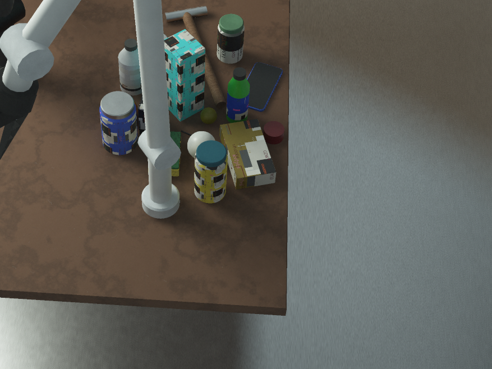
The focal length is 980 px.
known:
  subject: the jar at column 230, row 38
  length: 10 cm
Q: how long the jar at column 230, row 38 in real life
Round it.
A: 10 cm
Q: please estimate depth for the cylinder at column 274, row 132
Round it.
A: ~182 cm
